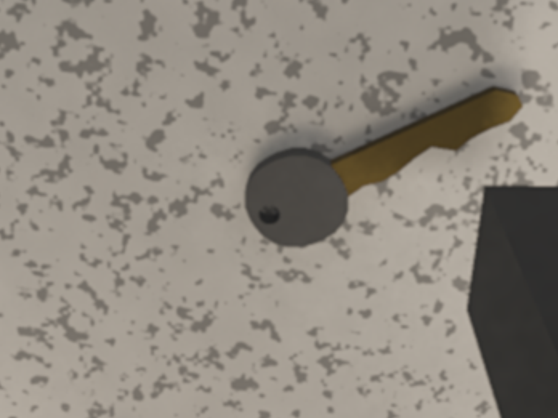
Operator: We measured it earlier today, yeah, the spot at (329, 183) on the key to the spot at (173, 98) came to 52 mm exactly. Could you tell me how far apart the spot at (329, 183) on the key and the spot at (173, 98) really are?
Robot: 52 mm.
